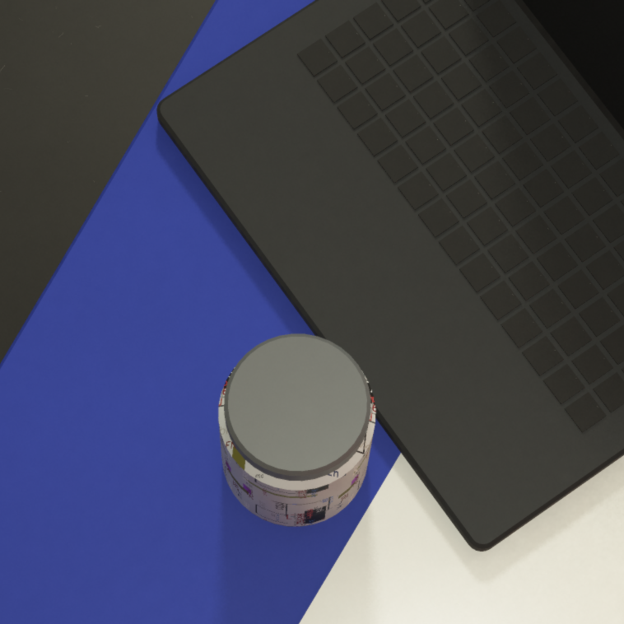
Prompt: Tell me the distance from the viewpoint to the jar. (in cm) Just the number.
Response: 113.7

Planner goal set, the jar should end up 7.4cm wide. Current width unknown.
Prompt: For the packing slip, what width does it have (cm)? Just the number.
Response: 7.6

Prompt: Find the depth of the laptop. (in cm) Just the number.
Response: 127.1

